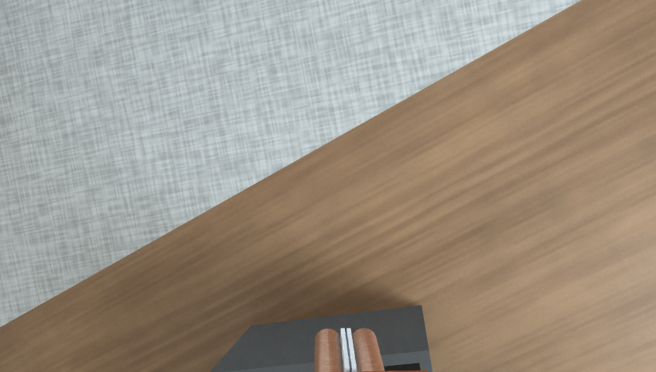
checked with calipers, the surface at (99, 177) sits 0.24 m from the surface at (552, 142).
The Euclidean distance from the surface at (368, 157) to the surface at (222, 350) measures 0.132 m.
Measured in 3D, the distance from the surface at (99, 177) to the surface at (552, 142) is 0.24 m.
